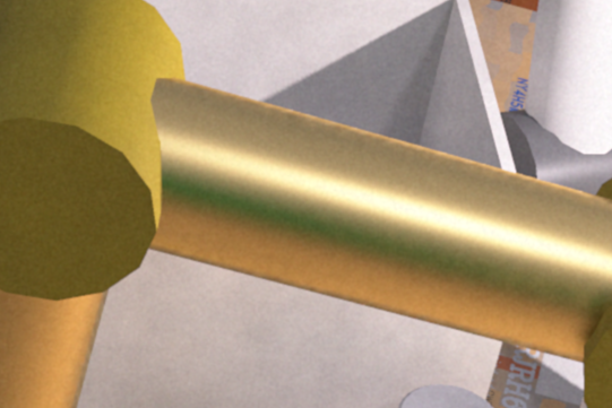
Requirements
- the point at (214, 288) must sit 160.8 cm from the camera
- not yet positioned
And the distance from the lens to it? 151.2 cm from the camera.
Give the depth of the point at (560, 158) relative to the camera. I'd estimate 171.6 cm.
